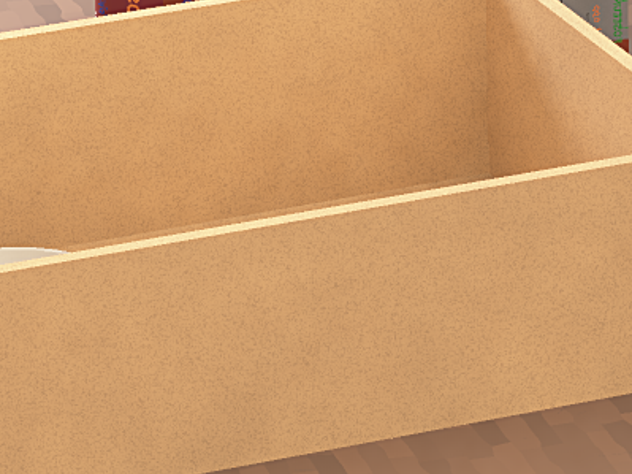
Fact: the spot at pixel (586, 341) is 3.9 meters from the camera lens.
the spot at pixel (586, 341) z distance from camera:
3.9 meters.
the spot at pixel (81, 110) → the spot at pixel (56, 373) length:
0.3 meters.
